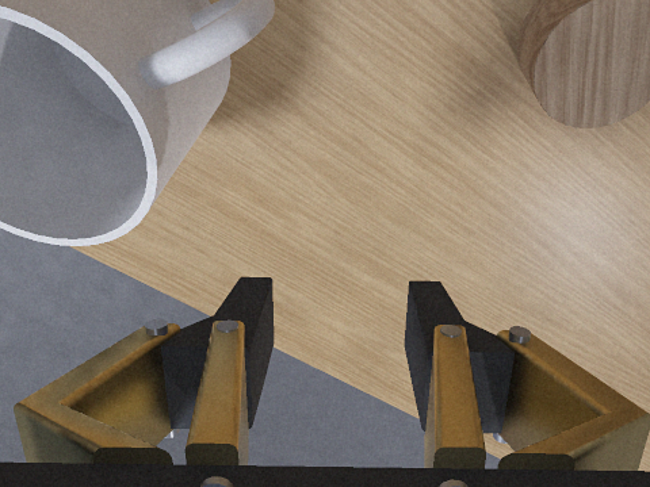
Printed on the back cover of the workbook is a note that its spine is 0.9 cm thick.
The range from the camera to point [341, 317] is 31.7 cm.
